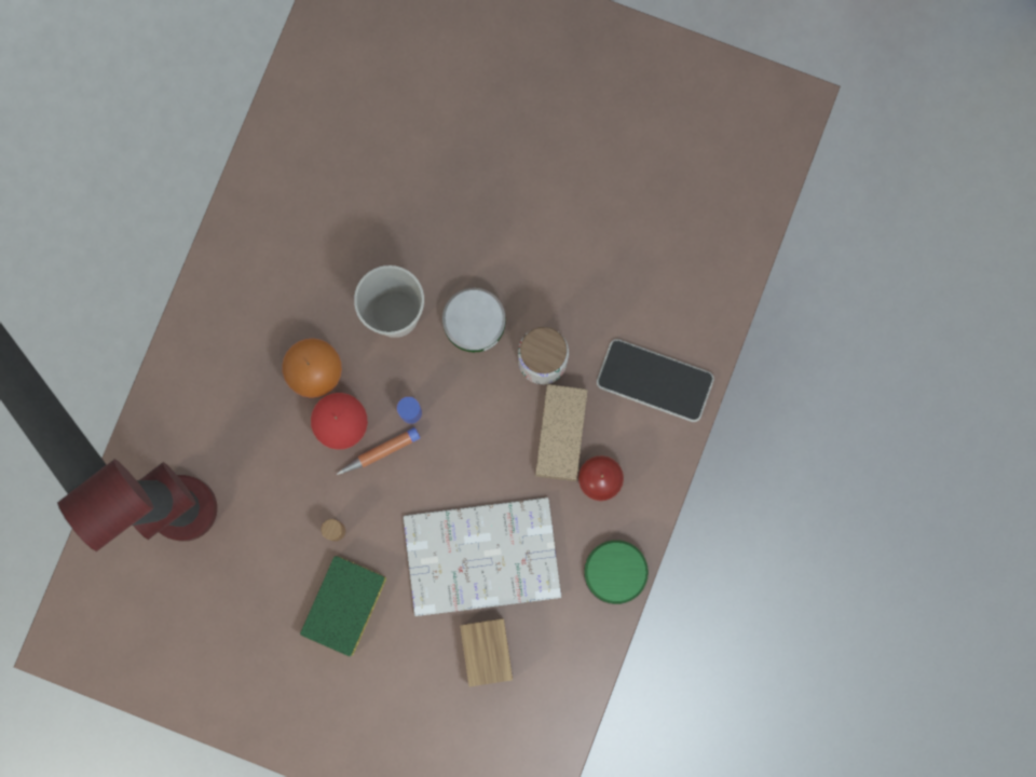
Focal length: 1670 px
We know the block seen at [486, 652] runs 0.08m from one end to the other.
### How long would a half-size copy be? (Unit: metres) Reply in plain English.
Going by the figure you gave, it's 0.04m.

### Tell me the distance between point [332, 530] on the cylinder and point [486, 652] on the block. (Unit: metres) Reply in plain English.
It comes to 0.26m.

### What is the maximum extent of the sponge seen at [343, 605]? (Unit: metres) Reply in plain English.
0.11m end to end.

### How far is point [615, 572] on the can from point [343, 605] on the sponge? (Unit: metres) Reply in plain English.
I get 0.36m.

